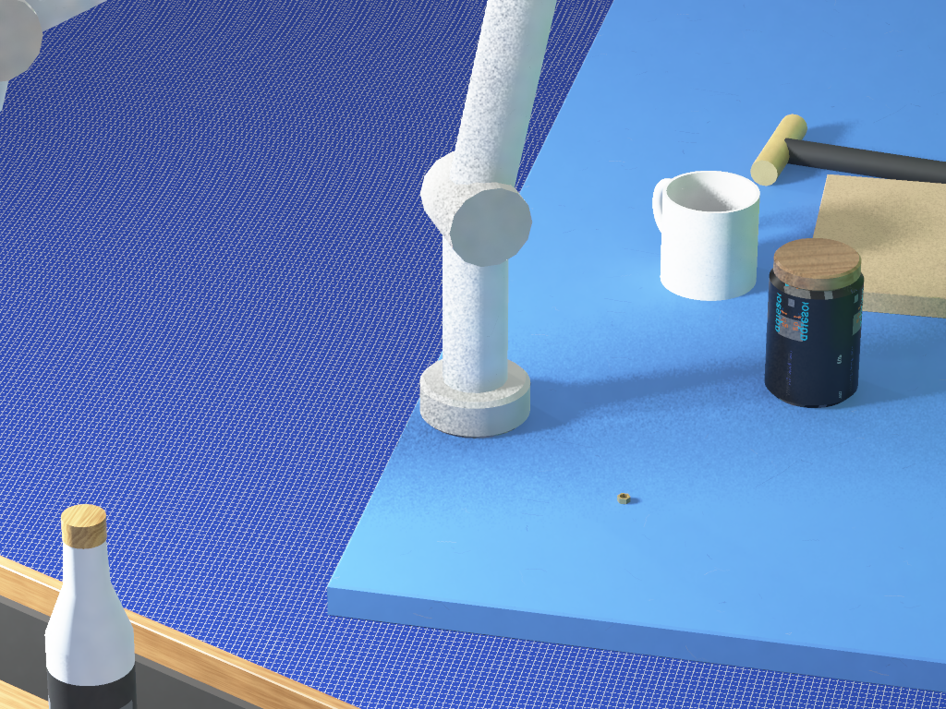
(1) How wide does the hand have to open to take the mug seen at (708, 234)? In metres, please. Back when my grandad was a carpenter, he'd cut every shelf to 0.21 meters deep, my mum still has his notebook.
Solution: 0.09
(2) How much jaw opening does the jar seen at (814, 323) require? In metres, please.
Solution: 0.08
